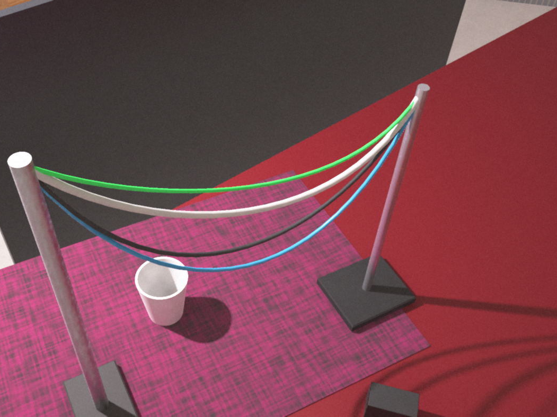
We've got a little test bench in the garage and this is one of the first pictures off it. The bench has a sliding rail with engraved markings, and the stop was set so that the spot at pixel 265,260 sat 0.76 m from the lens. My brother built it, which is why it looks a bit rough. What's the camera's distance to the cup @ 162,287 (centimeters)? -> Around 92.2 centimeters
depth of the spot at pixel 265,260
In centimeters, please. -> 76 centimeters
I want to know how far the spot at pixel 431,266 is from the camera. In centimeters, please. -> Around 101.7 centimeters
